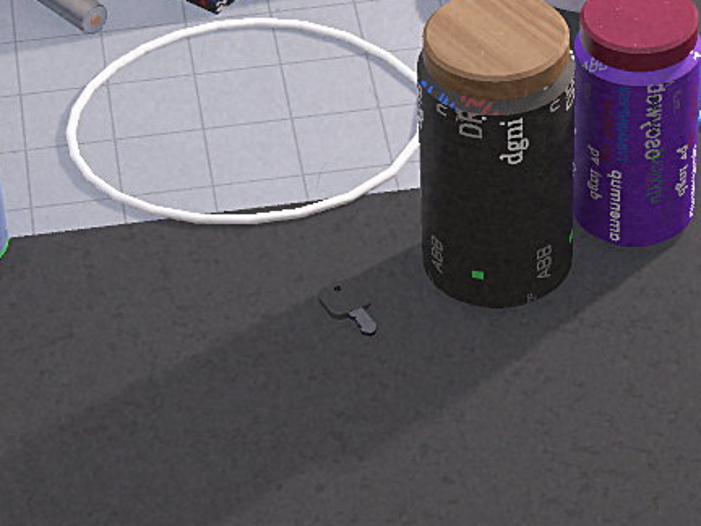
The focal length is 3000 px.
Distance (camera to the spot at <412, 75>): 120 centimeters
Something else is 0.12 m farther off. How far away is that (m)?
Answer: 1.32
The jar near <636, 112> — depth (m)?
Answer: 1.08
